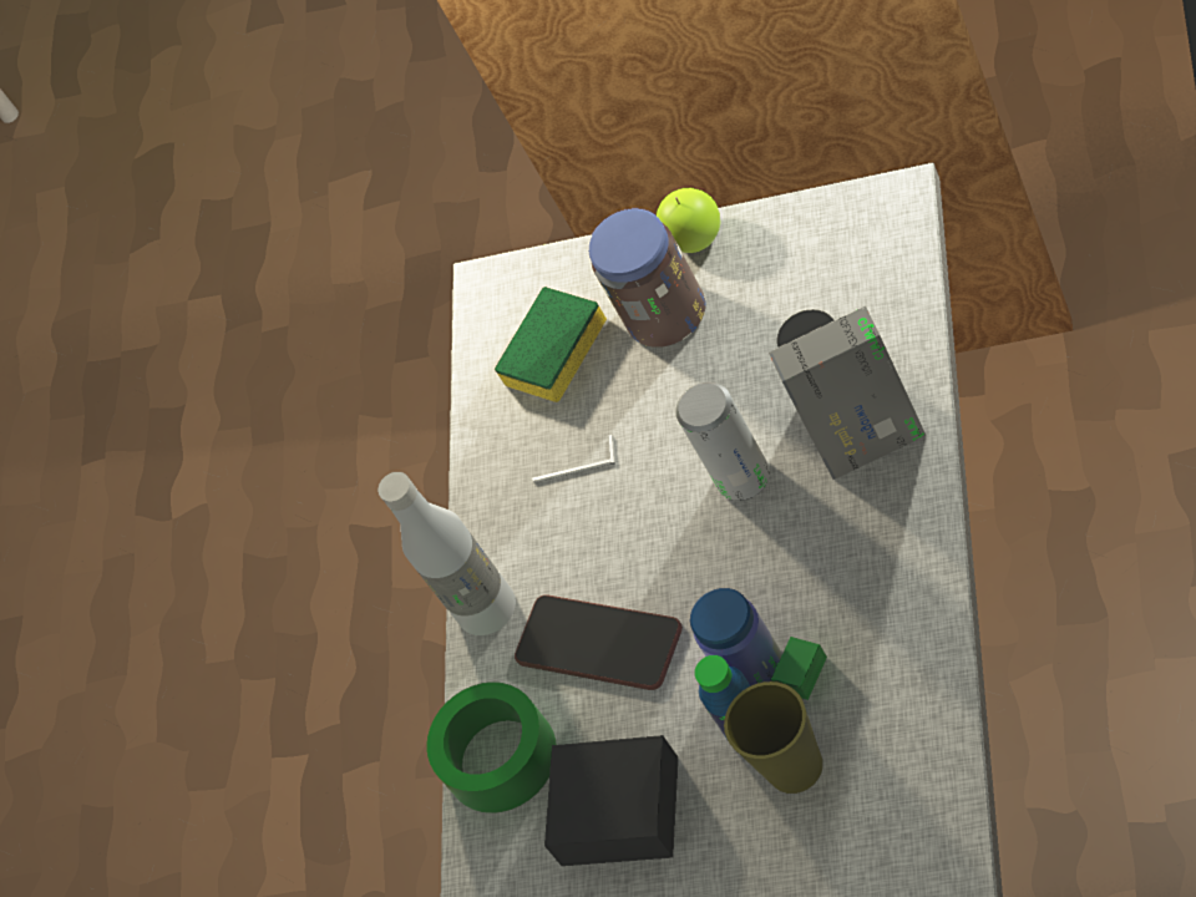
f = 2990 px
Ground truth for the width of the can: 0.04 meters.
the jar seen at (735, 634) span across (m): 0.04
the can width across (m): 0.04
